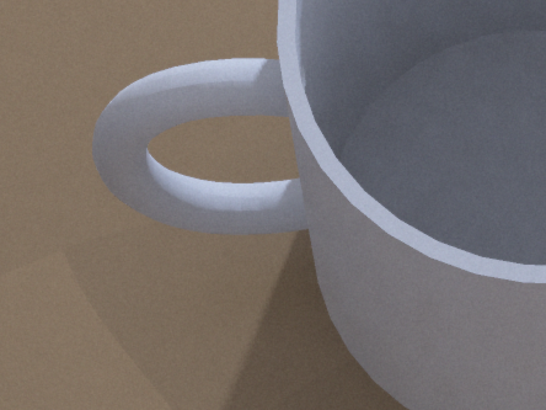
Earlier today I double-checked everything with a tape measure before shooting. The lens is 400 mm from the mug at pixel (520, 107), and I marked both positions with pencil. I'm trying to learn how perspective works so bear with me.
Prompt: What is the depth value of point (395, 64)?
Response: 397 mm

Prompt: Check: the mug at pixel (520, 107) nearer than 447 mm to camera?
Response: Yes

